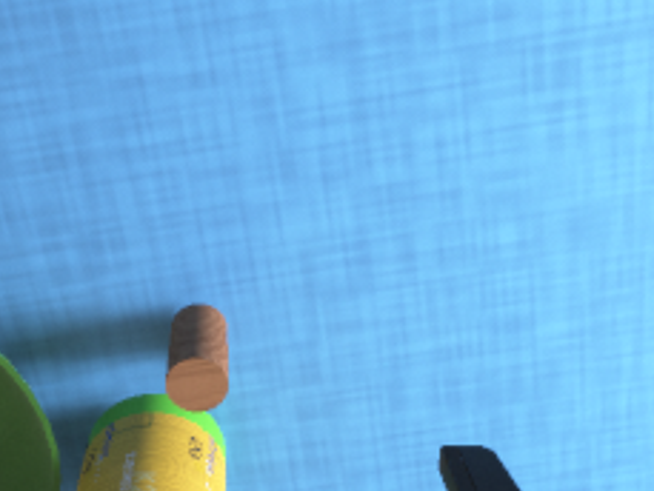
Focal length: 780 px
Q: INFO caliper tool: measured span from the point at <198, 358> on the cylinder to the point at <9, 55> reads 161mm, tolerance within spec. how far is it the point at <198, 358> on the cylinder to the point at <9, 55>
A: 161mm
